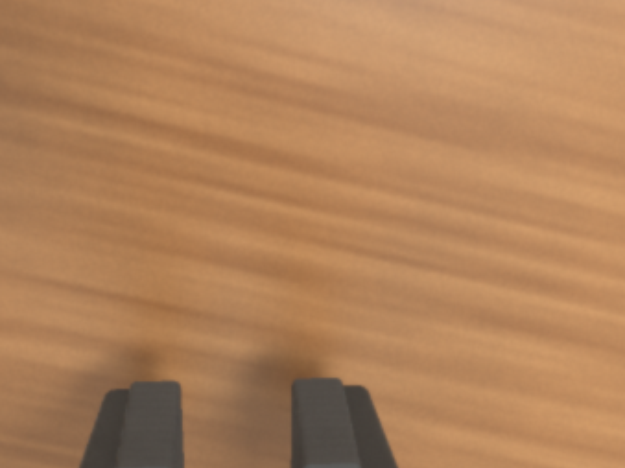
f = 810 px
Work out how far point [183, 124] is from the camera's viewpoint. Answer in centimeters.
11.2 cm
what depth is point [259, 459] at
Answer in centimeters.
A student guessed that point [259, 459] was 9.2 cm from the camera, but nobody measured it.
13.6 cm
